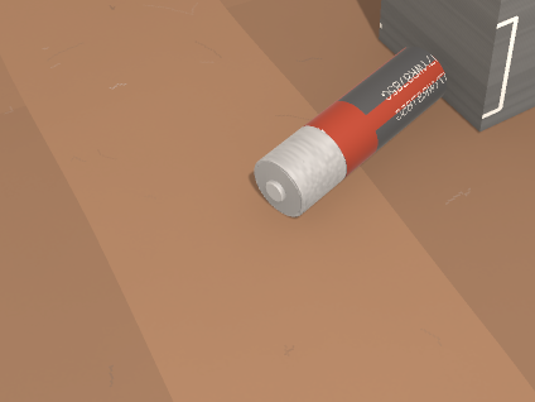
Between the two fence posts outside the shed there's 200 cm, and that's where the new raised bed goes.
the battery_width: 1.4 cm
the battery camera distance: 22.2 cm
